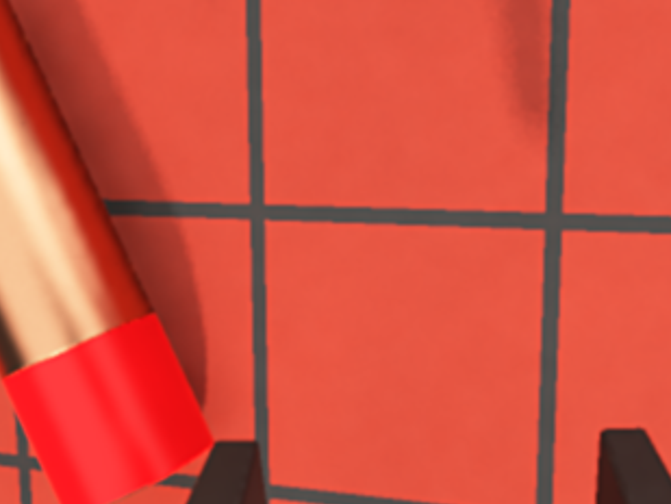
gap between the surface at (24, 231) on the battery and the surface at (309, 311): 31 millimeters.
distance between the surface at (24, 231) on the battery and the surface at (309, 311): 31 millimeters.
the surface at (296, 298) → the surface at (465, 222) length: 22 millimeters.
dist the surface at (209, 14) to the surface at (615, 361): 58 millimeters.
